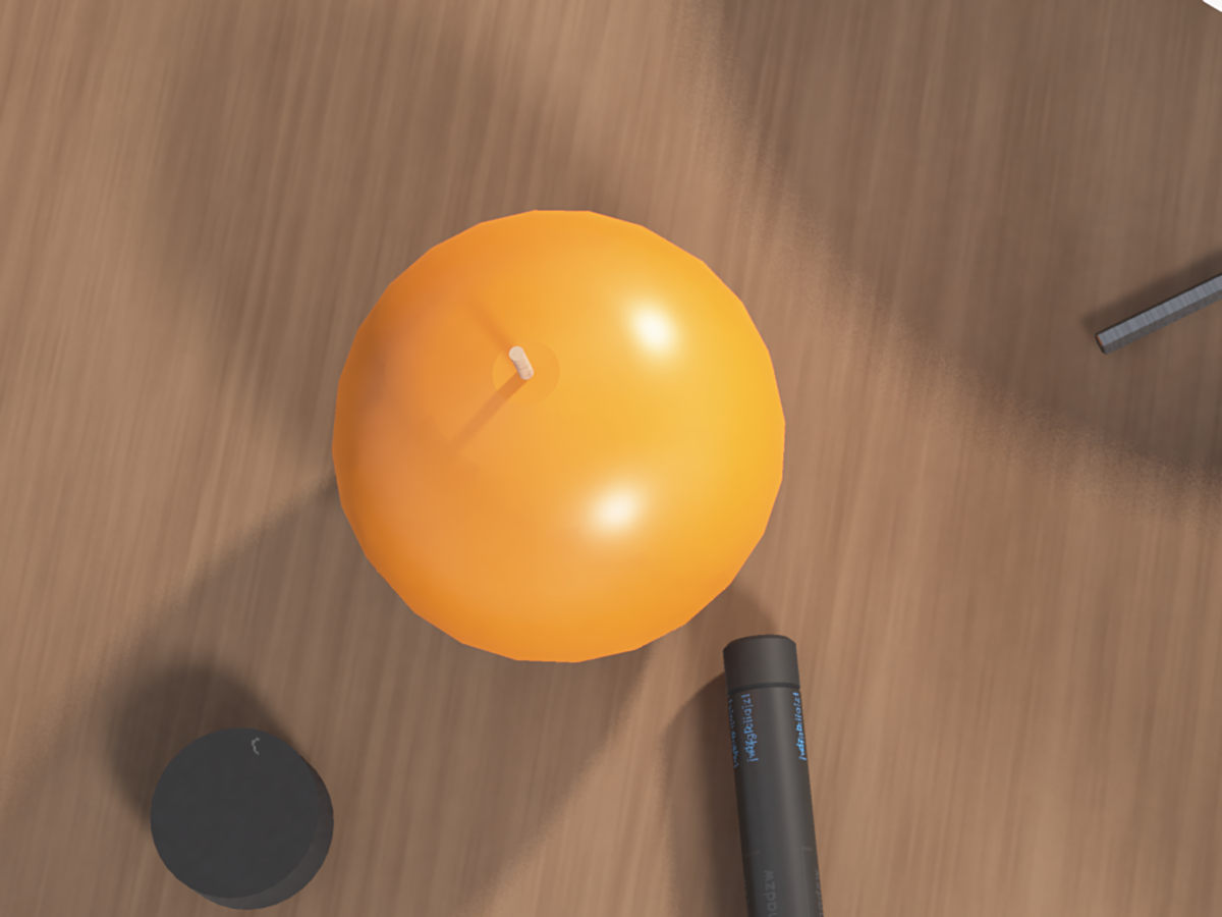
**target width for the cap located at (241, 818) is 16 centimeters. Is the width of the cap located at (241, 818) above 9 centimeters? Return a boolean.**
false

